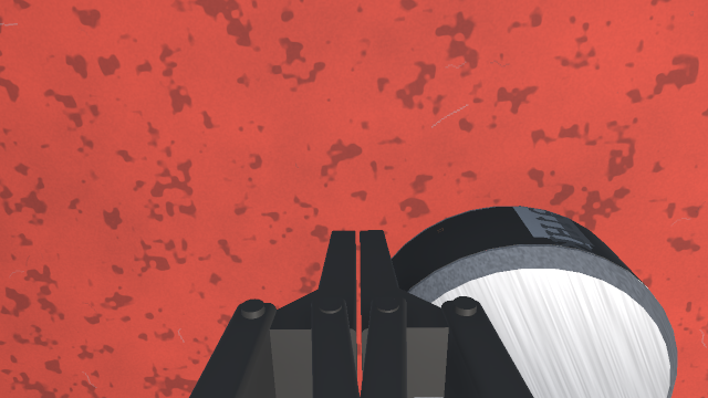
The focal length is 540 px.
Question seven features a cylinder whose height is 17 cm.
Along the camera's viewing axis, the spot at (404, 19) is 14 cm out.
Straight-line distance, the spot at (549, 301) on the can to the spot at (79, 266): 14 cm.
